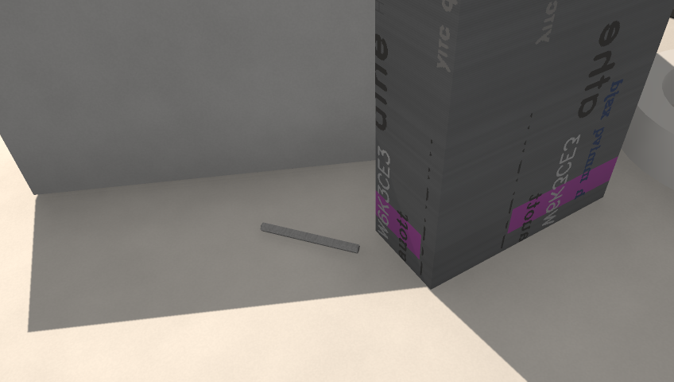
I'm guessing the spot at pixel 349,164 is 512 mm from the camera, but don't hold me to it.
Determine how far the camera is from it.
~257 mm
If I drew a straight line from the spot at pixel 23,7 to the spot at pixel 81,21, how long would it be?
~19 mm
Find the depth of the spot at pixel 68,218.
~238 mm
